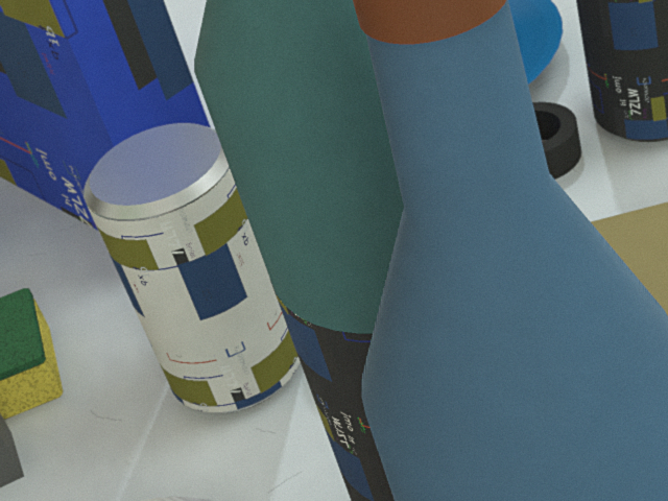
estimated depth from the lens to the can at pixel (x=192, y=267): 54.5cm
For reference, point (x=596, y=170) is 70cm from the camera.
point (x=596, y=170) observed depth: 70cm
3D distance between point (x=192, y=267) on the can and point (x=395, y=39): 32.3cm
